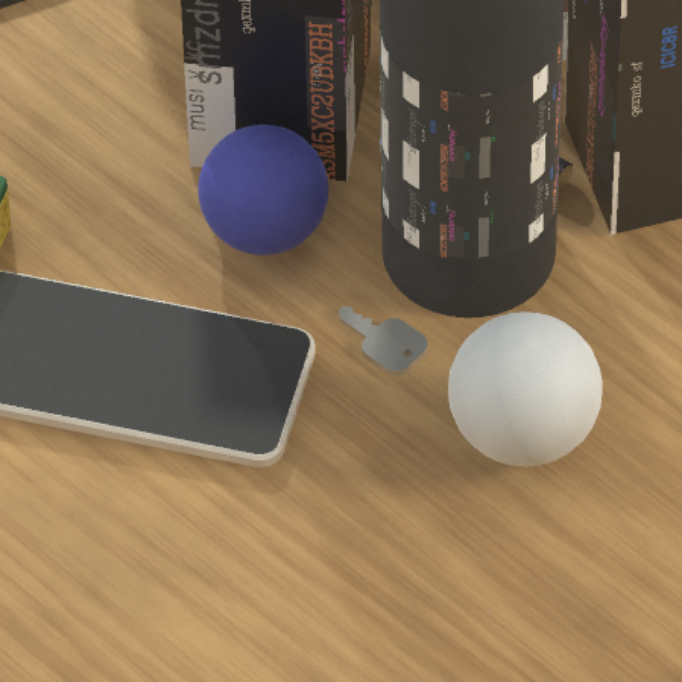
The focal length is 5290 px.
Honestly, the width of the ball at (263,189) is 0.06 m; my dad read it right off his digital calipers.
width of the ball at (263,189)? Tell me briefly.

0.06 m wide.

